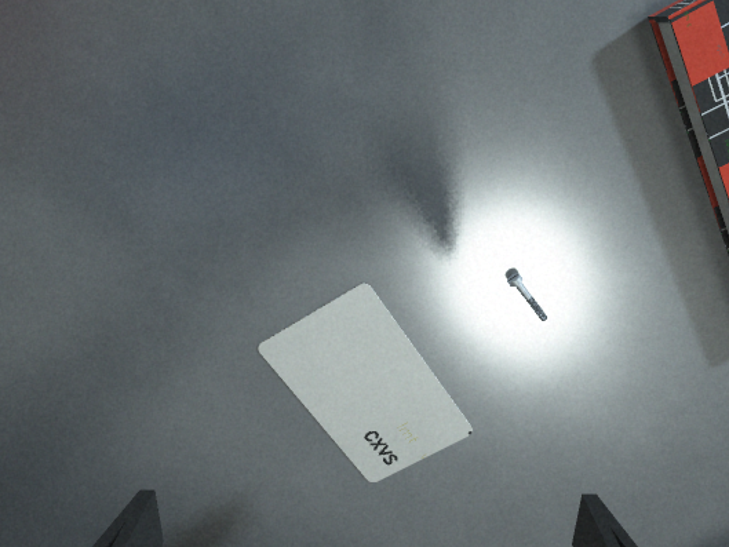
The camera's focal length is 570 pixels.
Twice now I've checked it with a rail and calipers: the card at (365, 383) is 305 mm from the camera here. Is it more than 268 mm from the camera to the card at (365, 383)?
Yes
